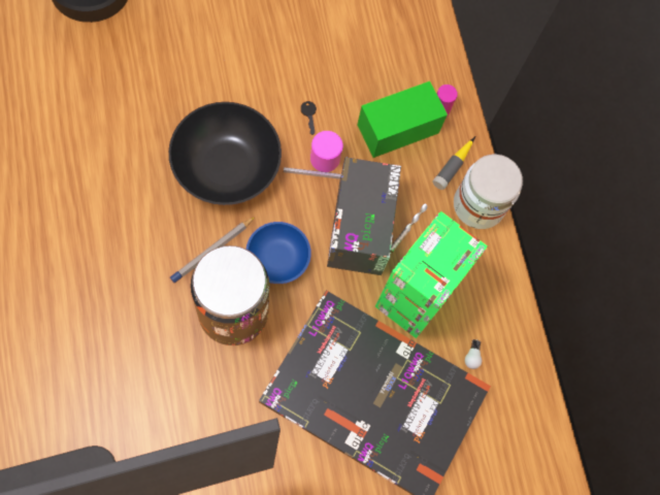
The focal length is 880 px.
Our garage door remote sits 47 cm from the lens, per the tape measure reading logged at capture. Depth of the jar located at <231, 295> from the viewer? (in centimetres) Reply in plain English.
Seen from the camera, the jar located at <231, 295> lies at a depth of 94.1 cm.
